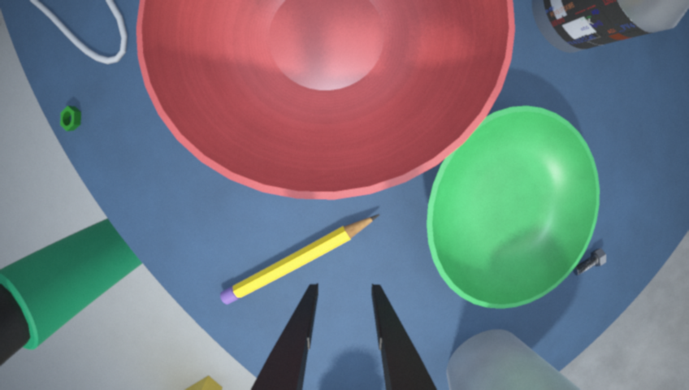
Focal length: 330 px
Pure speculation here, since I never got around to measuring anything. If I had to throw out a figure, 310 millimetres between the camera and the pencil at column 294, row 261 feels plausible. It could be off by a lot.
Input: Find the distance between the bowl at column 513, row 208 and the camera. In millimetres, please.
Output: 195
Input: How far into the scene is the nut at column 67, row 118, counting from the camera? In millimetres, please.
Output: 177
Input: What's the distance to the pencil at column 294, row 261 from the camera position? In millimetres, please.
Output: 194
